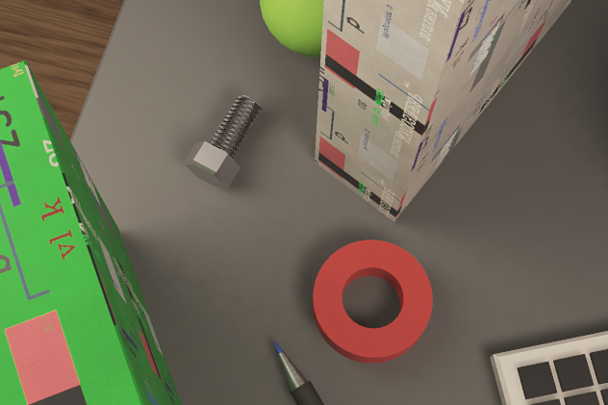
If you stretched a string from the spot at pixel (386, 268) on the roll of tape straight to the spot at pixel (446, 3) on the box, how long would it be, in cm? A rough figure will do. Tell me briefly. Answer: About 23 centimetres, straight-line.
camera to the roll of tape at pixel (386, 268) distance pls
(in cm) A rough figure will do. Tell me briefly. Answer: That's 57 centimetres.
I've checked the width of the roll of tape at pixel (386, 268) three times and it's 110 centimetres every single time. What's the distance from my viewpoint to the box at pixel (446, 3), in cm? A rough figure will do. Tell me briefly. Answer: Looks like 36 centimetres.
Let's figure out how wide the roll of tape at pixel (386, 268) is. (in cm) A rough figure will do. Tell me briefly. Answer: I think there's been a mix-up: it looks like 6 centimetres, not 110 centimetres.
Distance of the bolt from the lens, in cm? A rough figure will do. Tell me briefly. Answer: Estimated at 60 centimetres.
